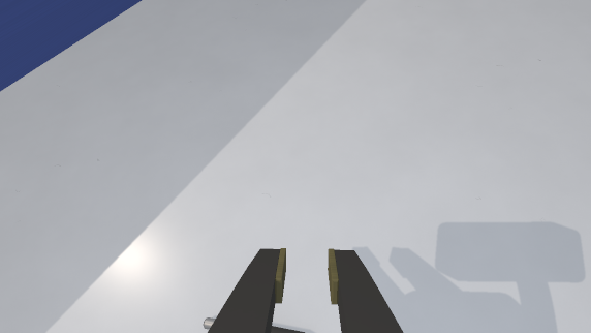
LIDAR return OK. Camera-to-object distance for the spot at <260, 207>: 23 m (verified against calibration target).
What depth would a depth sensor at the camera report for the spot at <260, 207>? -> Roughly 0.268 m. The 23 m figure must have the wrong number or unit.
